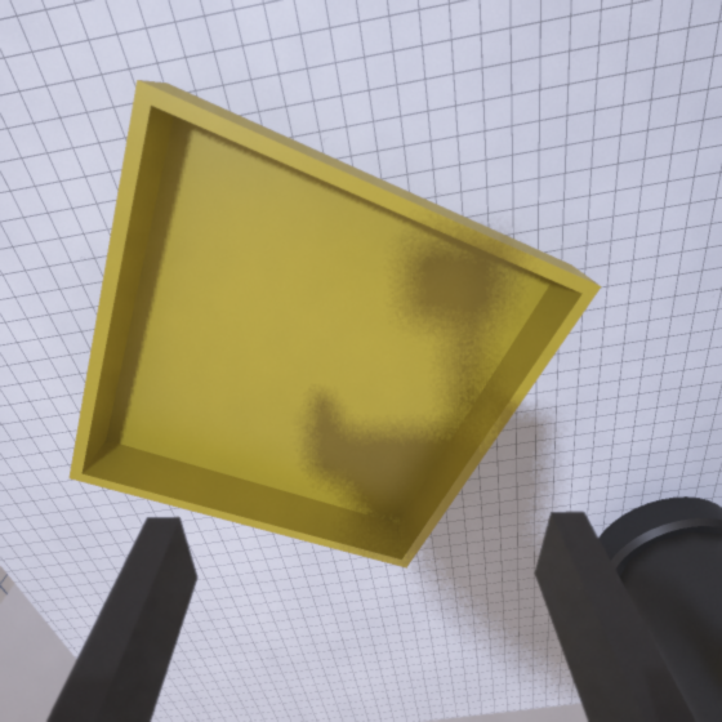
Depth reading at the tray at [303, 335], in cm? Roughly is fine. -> 23 centimetres.
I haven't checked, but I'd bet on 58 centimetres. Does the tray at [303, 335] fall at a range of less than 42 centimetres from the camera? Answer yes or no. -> Yes.
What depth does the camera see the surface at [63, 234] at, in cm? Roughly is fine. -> 20 centimetres.
